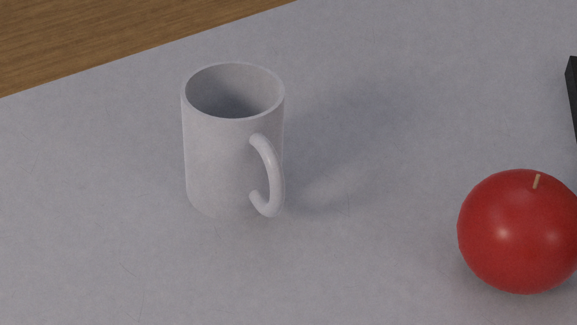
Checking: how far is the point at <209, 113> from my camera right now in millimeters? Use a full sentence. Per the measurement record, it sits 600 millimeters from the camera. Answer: The distance from the camera to the point at <209, 113> is 600 millimeters.
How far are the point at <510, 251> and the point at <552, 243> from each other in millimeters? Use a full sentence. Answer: The 3D distance between the point at <510, 251> and the point at <552, 243> comes to 26 millimeters.
